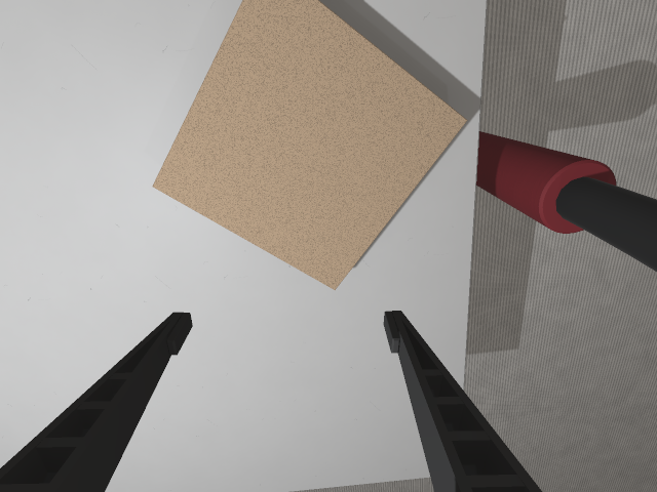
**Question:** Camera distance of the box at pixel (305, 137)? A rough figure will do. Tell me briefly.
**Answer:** Around 34 cm.

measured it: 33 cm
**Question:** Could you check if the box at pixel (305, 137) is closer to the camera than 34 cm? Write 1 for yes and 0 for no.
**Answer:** 1

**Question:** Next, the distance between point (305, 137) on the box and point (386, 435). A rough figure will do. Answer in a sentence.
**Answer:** I get 49 cm.

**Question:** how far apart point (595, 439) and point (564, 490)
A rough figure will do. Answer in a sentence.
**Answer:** I get 36 cm.

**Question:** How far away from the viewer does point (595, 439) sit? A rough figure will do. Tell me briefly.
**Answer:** 154 cm from the camera.

